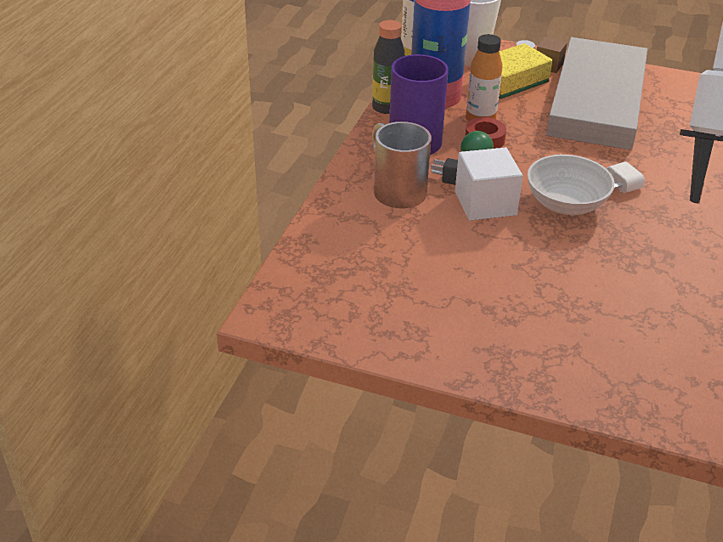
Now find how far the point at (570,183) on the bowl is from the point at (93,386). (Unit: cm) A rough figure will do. 77 centimeters
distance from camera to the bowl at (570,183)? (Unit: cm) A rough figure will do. 119 centimeters
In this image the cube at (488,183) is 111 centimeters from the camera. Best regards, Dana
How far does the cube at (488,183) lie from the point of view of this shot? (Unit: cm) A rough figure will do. 111 centimeters
